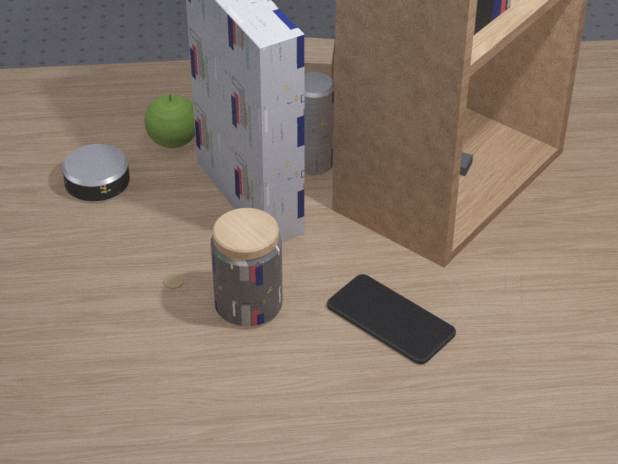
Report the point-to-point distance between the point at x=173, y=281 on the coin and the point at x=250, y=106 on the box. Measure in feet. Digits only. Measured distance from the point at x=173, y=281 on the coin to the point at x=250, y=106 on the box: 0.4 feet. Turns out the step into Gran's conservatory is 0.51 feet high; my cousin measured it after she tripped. 0.4
